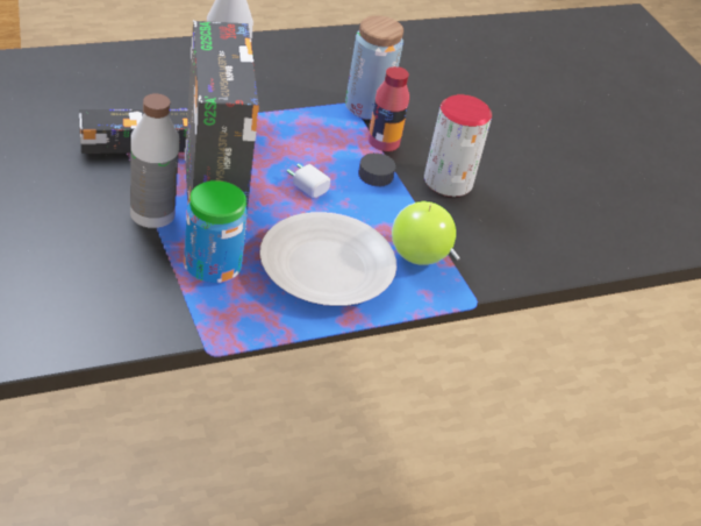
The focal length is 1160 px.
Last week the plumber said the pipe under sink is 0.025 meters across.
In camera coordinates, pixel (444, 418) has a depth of 2.37 meters.
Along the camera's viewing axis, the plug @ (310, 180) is 1.47 meters out.
